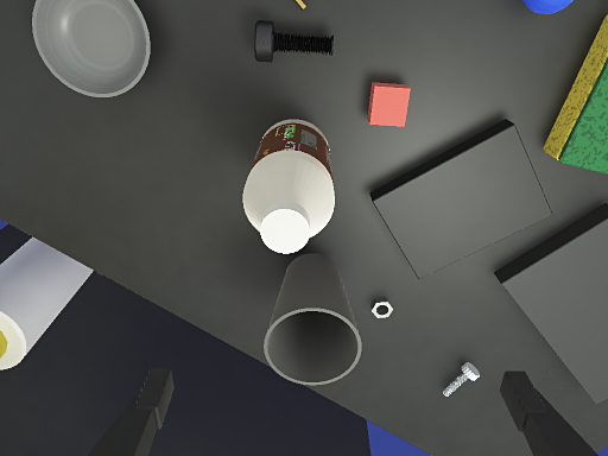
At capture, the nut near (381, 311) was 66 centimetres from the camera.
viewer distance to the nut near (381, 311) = 66 centimetres.
